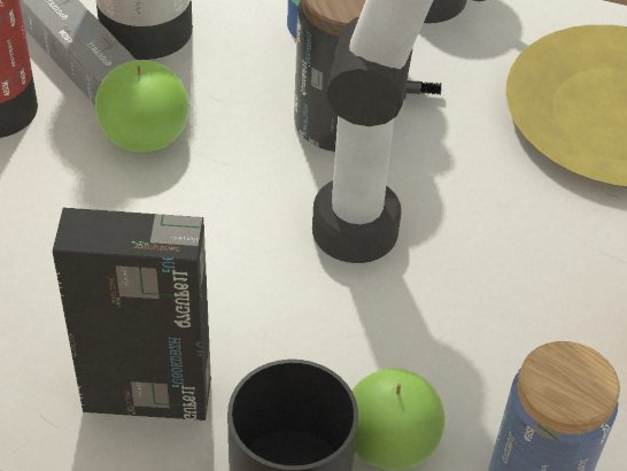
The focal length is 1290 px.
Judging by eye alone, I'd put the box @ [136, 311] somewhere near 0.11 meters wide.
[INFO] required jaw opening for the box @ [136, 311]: 0.1 meters
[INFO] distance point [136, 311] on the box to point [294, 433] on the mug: 0.17 meters
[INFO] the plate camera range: 1.18 meters
